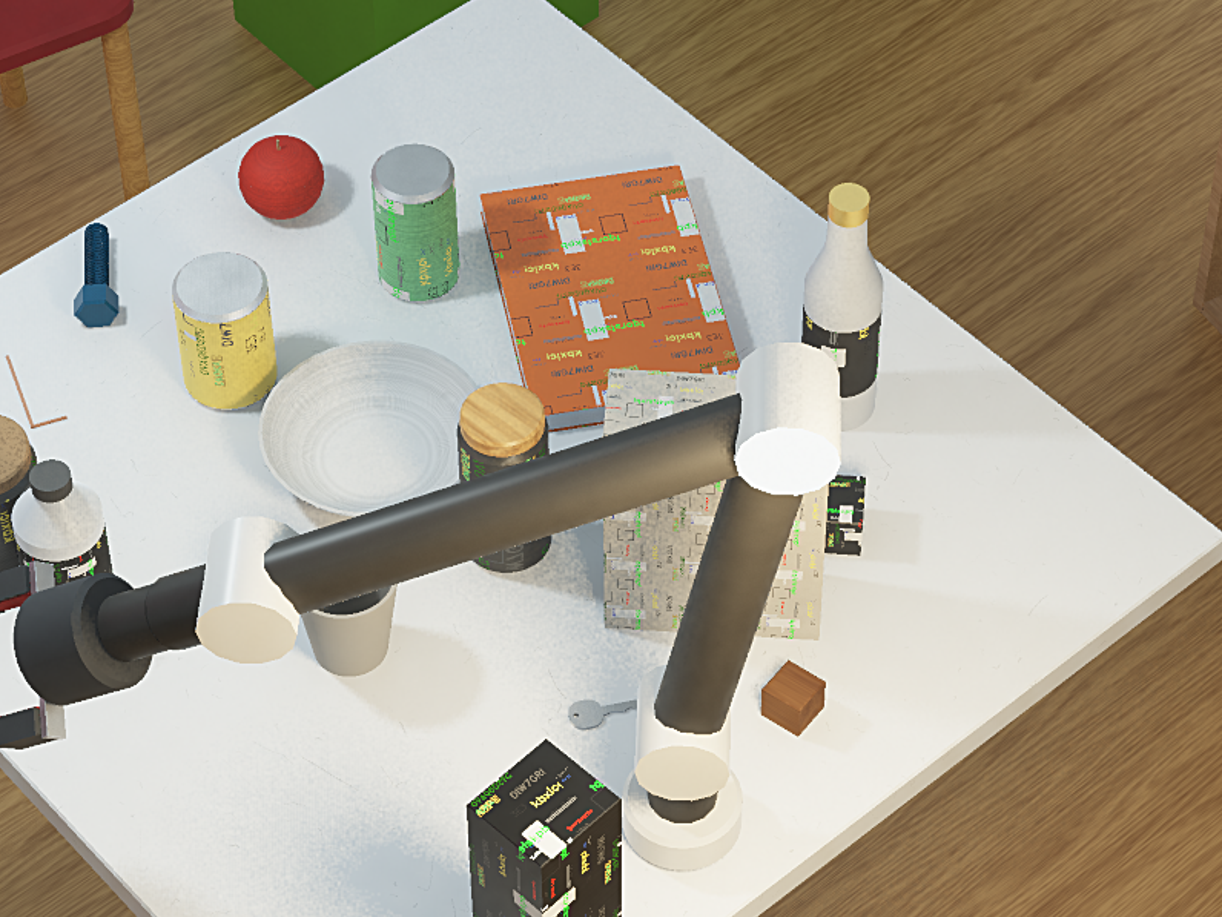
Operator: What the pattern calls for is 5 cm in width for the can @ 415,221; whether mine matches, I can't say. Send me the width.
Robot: about 6 cm
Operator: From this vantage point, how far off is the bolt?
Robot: about 289 cm
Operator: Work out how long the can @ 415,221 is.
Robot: about 13 cm
